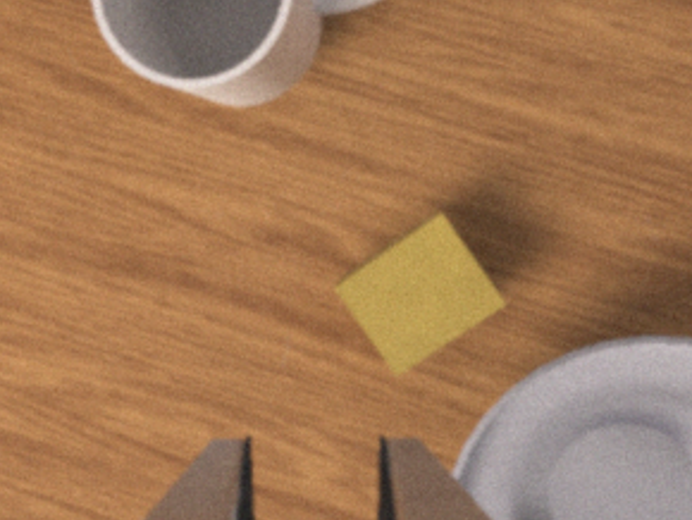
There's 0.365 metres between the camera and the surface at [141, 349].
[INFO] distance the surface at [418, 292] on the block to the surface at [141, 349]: 0.115 metres
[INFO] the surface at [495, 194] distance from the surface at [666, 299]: 0.072 metres
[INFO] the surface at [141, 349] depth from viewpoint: 0.365 metres
